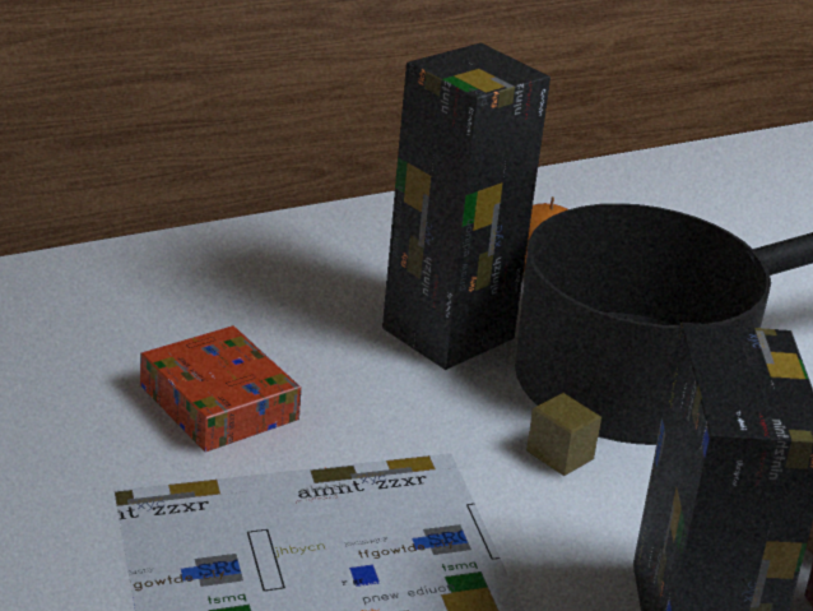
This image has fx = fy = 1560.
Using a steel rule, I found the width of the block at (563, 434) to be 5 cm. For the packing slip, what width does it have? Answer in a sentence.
You said it's 5 cm.

